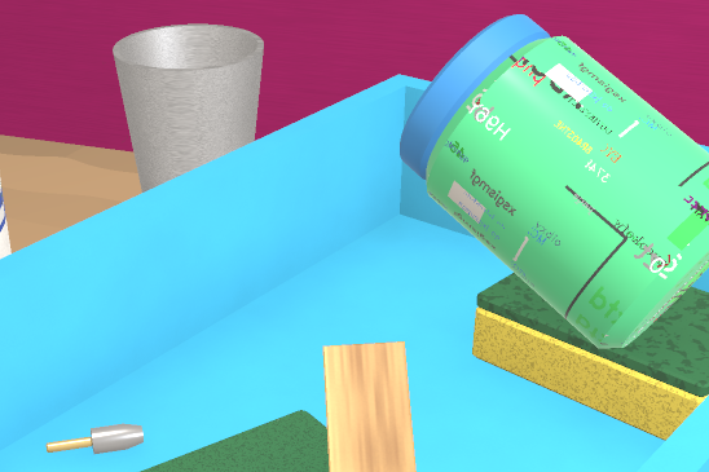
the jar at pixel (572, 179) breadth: 7.6 cm
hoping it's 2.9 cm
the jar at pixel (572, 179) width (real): 7.6 cm
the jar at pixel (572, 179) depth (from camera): 42 cm
